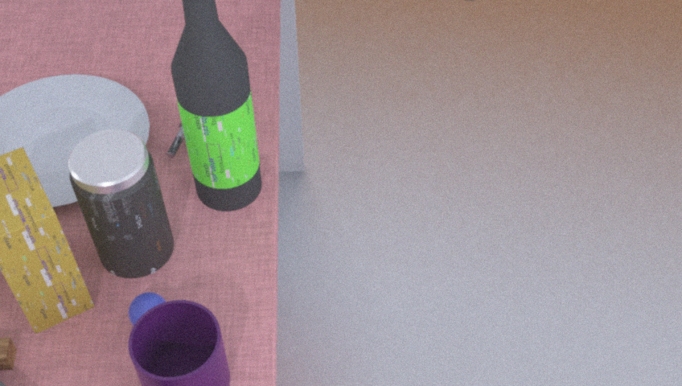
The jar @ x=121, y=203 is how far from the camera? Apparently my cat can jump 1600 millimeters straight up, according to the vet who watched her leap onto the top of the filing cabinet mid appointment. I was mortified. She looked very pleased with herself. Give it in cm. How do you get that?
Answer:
Physical size ≈ 7.7 cm
Endpoints: (83, 216), (160, 191)
Apparent size = √((160 − 83)² + (216 − 191)²) = 81 px
Focal length ≈ 850 px
Distance = focal length × physical size / apparent size = 850 × 7.7 / 81 = 80.8 cm
